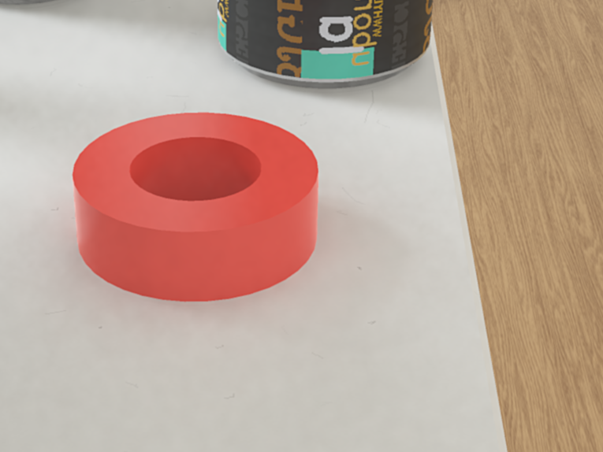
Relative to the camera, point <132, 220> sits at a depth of 33 centimetres.
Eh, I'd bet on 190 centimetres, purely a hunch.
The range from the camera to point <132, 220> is 33 centimetres.
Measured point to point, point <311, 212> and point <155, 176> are 4 centimetres apart.
